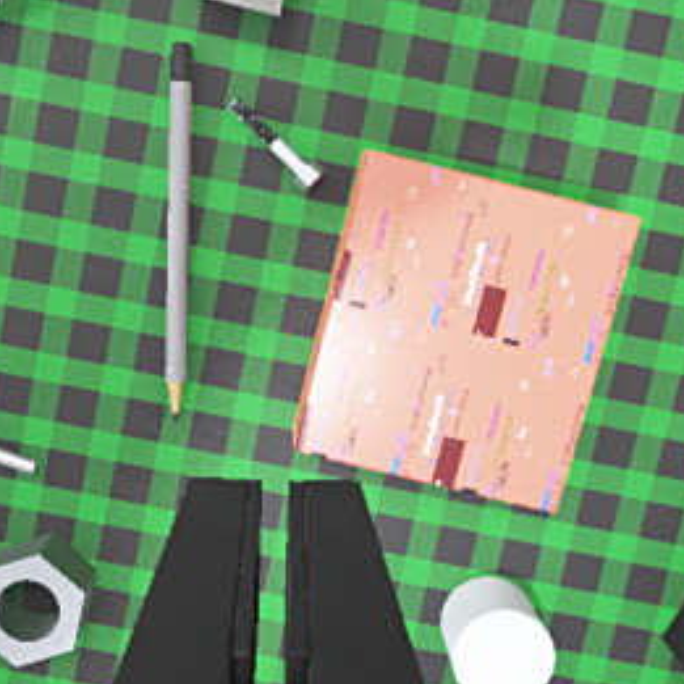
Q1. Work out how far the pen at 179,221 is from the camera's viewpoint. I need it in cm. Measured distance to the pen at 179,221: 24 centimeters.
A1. 24 centimetres

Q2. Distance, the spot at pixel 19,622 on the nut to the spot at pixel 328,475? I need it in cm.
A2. around 10.3 centimetres

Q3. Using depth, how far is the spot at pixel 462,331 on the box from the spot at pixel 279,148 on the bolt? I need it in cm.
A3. around 7.3 centimetres

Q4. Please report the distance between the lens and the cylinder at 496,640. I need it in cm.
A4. around 25.3 centimetres

